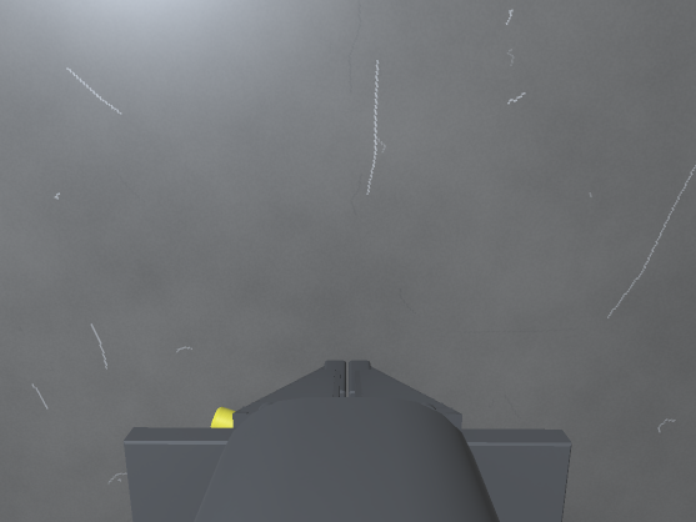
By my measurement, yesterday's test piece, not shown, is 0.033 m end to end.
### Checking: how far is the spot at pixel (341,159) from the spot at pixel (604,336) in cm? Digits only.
10.4

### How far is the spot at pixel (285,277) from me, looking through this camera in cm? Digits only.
15.5

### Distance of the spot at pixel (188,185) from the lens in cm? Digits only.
14.7

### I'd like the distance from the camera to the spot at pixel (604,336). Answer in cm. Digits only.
15.8

